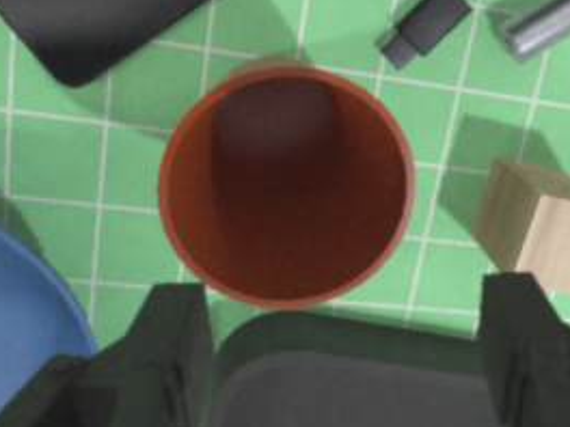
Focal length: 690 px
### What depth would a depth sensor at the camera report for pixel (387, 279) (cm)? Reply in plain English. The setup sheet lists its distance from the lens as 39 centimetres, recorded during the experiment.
In camera coordinates, pixel (387, 279) has a depth of 39 cm.

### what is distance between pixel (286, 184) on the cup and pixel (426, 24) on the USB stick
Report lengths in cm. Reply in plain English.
The distance from pixel (286, 184) on the cup to pixel (426, 24) on the USB stick is 10.5 cm.

